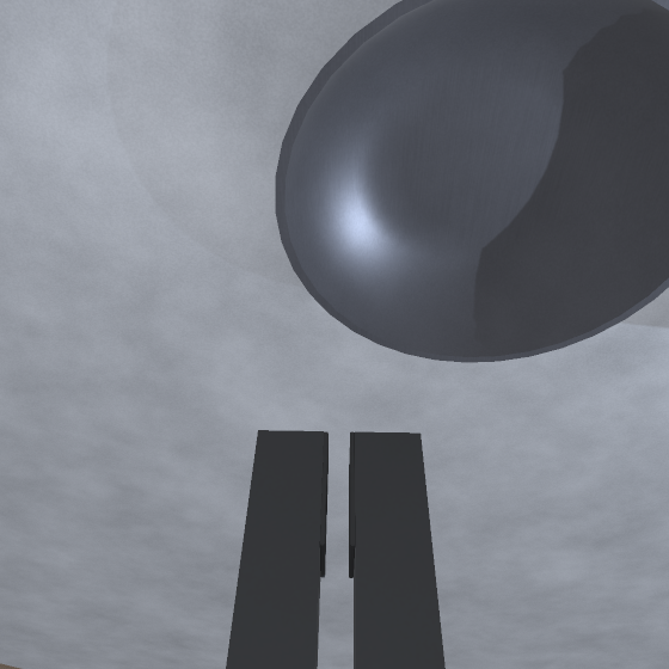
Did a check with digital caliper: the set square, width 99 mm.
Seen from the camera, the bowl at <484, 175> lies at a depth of 205 mm.
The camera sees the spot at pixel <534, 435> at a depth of 316 mm.
